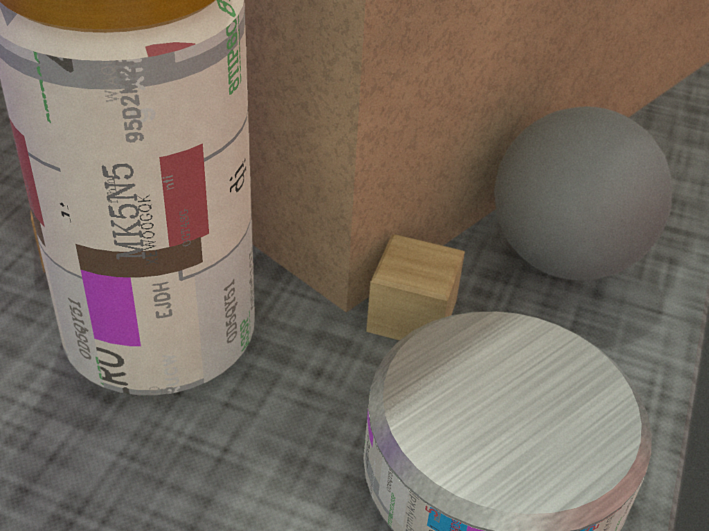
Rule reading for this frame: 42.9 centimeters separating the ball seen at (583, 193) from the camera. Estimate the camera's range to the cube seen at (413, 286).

42.5 centimeters

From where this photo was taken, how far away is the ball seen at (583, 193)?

42.9 centimeters

